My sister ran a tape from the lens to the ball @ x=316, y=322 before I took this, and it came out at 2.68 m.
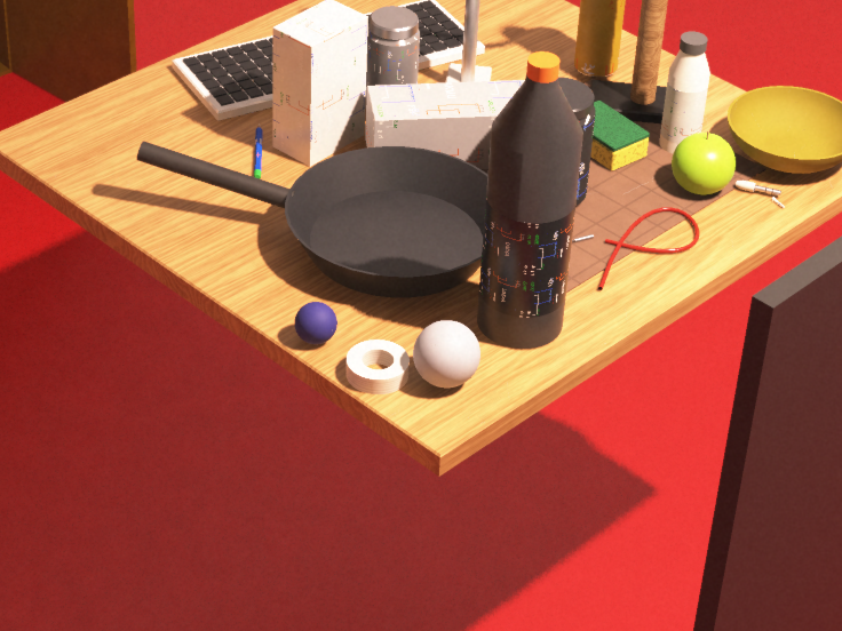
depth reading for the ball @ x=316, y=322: 2.68 m
